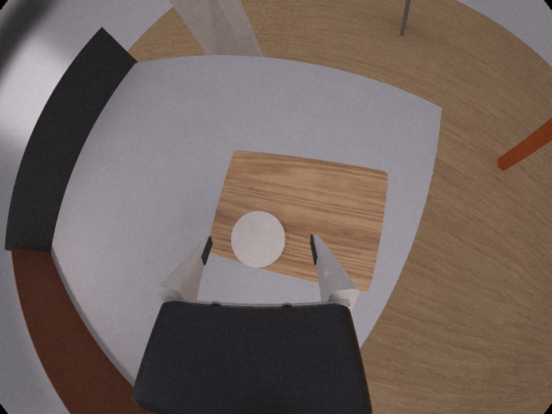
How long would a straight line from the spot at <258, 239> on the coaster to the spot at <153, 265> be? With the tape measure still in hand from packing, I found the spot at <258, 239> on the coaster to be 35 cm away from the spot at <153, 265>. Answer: 35 cm.
